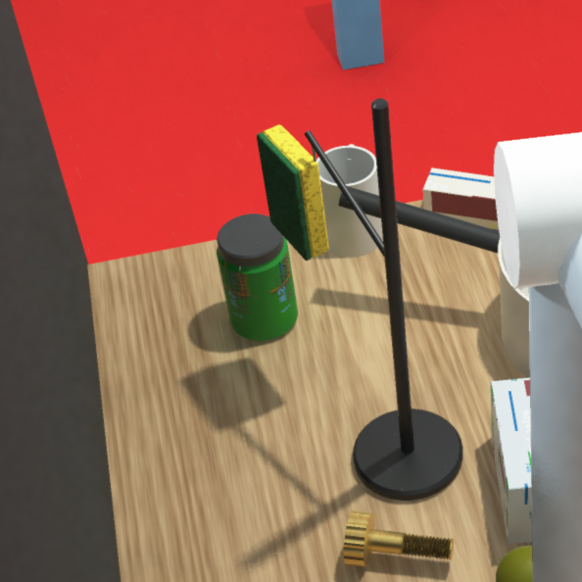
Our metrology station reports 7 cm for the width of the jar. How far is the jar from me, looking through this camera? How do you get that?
Real size = 7.0 cm (as stated)
Endpoints: (222, 283), (291, 270)
Size in pixels = √((291 − 222)² + (283 − 270)²) = 70 px
Focal length ≈ 1380 px
Depth = focal length × real size ÷ size in pixels = 1380 × 7.0 ÷ 70 = 138.0 cm
